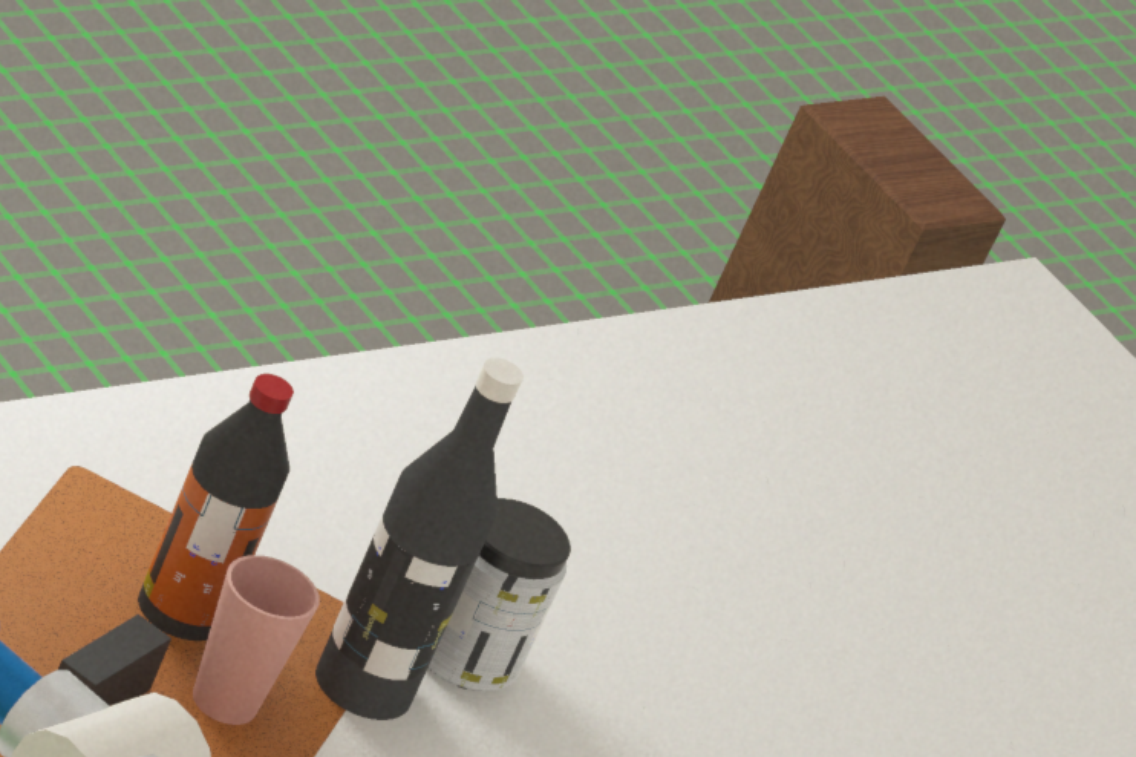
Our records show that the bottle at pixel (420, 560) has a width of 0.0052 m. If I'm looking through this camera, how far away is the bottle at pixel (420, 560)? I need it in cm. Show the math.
0.0052 m can't be right, so I'll go by the picture.
Physical size ≈ 7.4 cm
Endpoints: (383, 516), (476, 558)
Apparent size = √((476 - 383)² + (558 - 516)²) = 102 px
Focal length ≈ 5400 px
Depth = focal length · physical size / apparent size = 5400 · 7.4 / 102 = 391.8 cm
